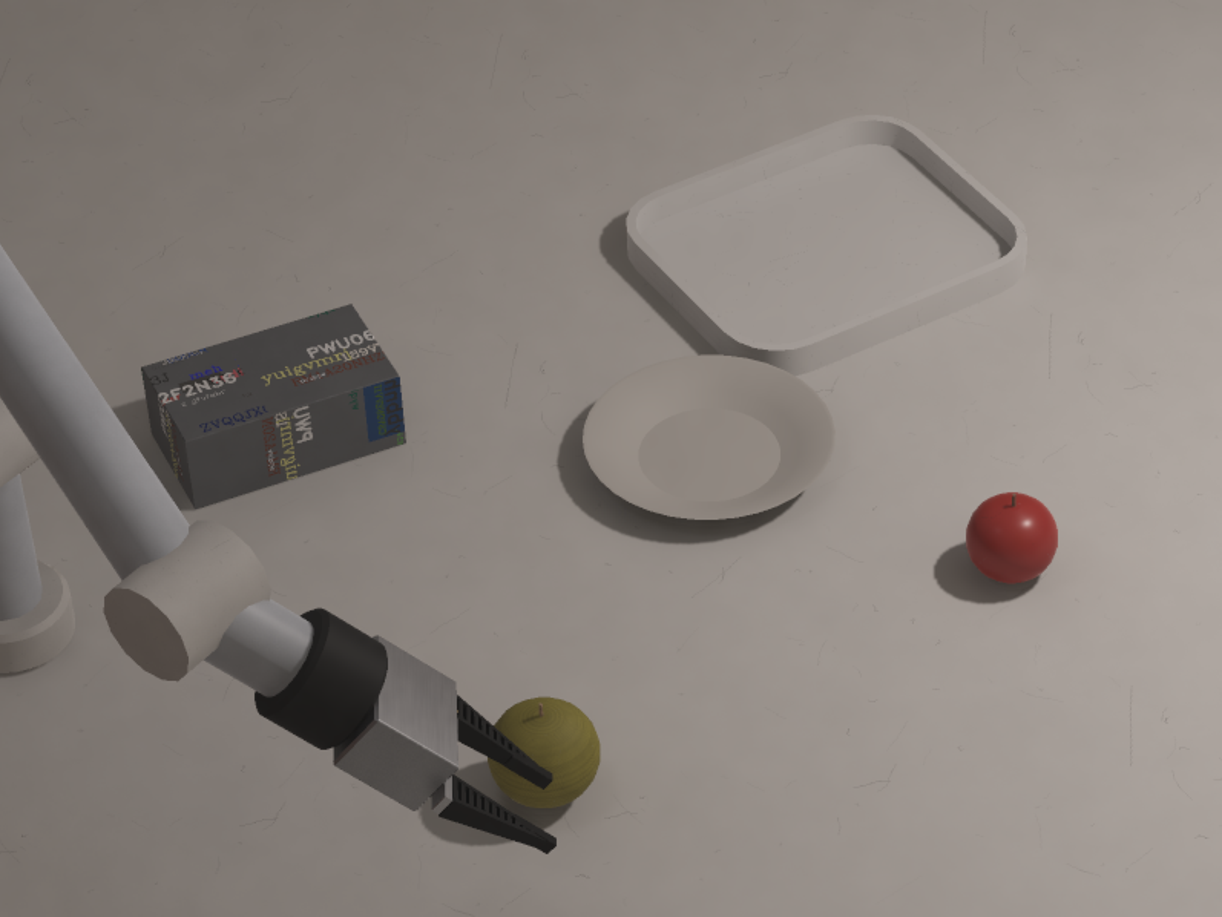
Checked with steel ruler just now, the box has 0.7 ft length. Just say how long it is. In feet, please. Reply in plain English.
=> 0.7 ft end to end.
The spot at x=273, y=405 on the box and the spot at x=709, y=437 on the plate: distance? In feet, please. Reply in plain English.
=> Straight line: 1.2 ft.
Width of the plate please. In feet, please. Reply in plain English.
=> 0.7 ft wide.
